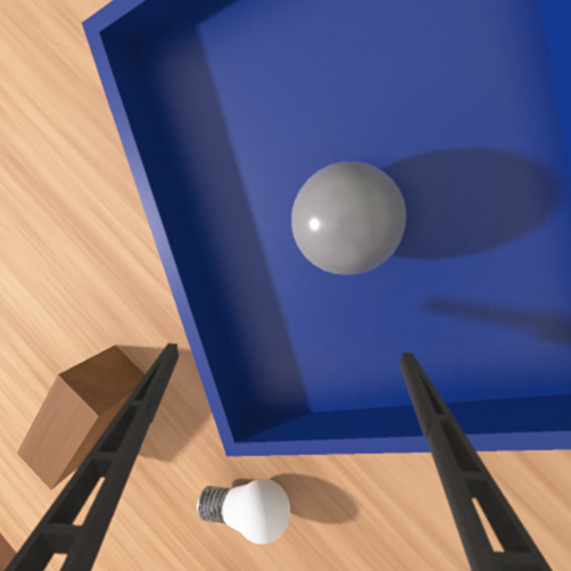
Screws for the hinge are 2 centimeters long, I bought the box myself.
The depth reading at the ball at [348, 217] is 11 centimeters.
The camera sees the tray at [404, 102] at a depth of 13 centimeters.
